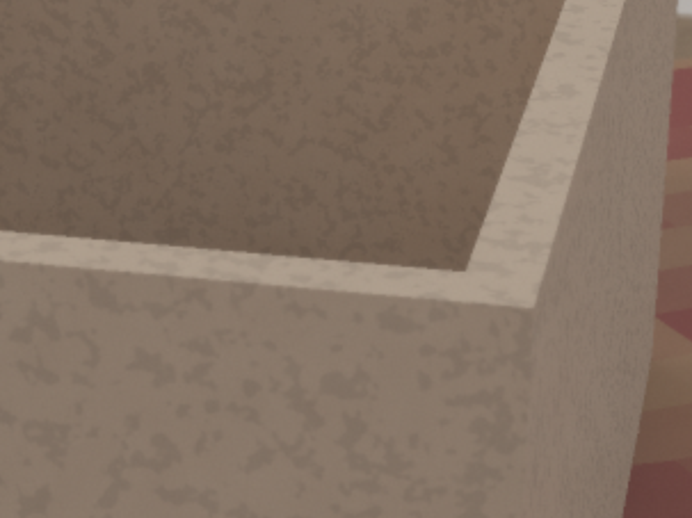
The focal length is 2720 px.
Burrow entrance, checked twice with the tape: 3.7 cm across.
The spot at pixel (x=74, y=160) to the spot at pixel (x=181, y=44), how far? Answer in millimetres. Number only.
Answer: 48
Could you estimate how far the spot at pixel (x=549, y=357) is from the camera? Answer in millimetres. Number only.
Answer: 396
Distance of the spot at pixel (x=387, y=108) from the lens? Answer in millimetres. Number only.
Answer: 749
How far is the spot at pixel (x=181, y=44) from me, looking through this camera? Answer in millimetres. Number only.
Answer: 752
